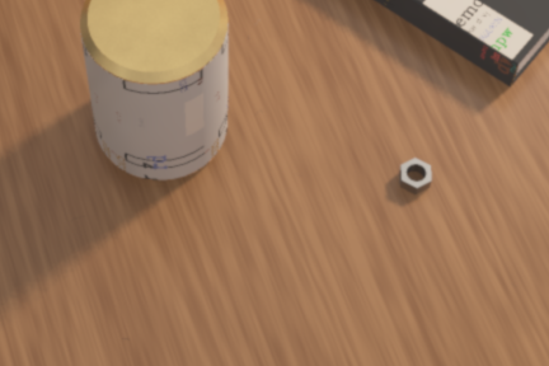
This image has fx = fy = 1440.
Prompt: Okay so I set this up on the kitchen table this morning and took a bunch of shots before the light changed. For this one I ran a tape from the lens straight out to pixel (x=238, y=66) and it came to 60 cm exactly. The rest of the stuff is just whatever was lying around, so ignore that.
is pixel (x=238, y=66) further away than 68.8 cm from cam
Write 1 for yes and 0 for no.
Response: 0

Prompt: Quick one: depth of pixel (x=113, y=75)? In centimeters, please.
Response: 50.7

